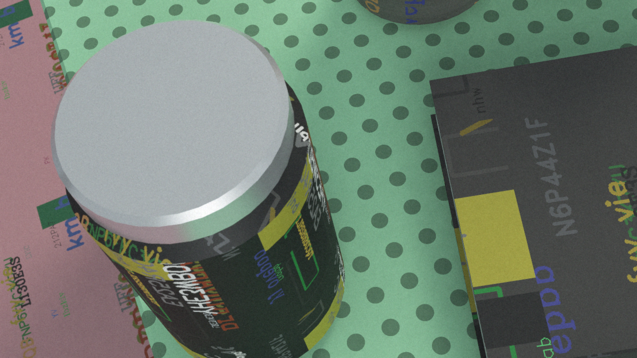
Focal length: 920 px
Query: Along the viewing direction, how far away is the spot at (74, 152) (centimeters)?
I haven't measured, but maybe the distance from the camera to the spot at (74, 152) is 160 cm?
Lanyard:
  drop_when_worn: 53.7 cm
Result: 25.6 cm
